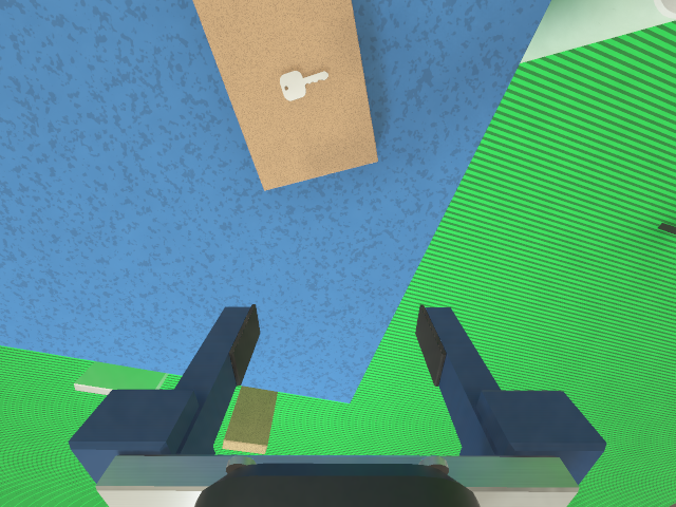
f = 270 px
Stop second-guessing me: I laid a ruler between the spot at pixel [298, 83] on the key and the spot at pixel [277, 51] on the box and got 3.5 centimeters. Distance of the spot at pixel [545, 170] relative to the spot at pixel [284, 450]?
254.9 centimeters
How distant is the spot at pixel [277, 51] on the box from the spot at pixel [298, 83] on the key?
3.5 centimeters
